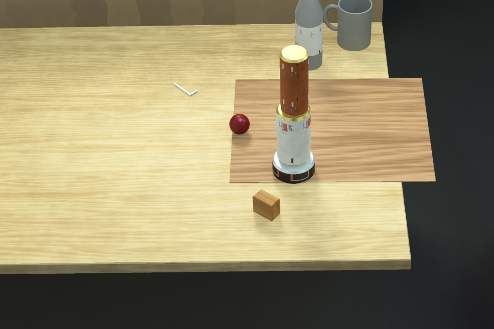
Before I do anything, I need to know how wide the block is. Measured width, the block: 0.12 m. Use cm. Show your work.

True size ~ 12.0 cm (given)
No estimate is needed, so the answer is 12.0 cm.
